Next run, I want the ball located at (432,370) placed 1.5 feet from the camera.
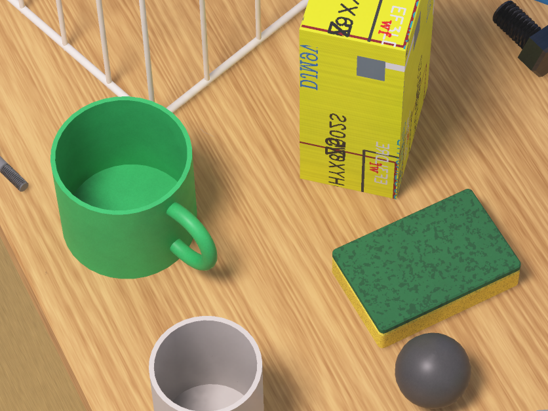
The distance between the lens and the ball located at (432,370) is 4.5 feet.
